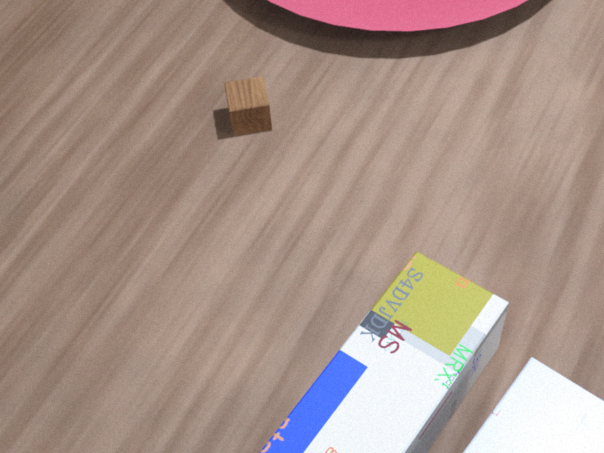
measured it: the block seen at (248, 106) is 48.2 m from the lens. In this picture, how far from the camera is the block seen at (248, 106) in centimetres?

That 48.2 m doesn't fit this picture. I'd estimate 48.2 cm.

